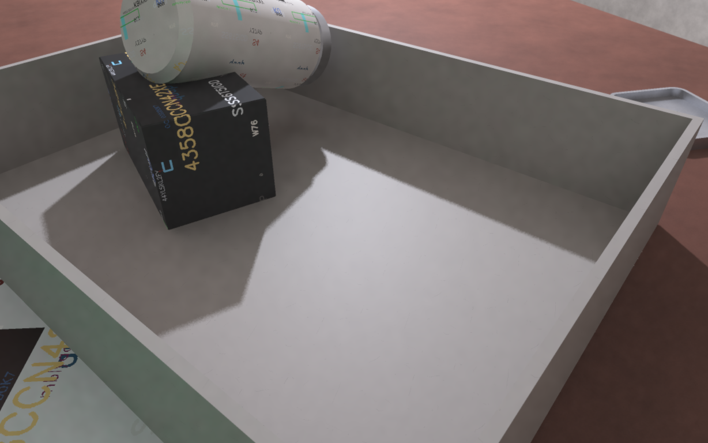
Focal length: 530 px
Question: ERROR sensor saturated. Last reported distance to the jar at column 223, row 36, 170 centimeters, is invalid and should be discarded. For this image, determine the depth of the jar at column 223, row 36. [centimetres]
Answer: 33.1 centimeters

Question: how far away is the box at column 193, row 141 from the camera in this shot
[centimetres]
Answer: 31.2 centimeters

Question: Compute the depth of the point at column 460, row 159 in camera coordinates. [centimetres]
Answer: 40.8 centimeters

